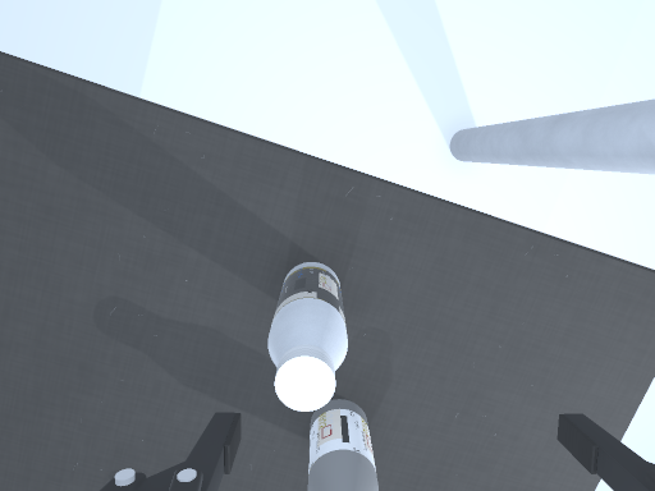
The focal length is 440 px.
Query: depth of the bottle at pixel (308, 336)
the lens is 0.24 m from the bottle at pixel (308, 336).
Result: 0.24 m
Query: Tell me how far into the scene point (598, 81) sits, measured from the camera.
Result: 1.241 m
